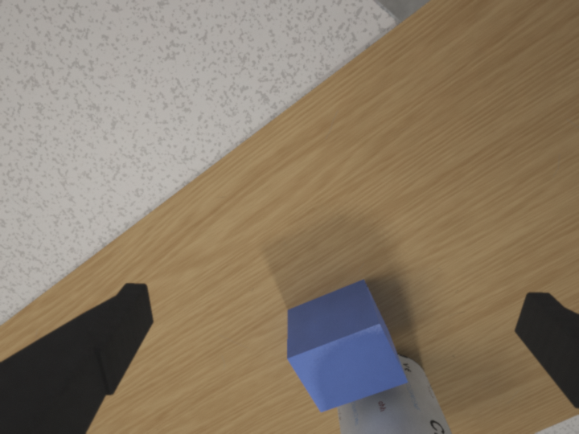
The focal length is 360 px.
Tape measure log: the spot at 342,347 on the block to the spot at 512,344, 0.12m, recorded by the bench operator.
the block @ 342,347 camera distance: 0.17m
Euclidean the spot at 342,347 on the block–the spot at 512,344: 0.12m
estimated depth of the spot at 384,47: 0.157m
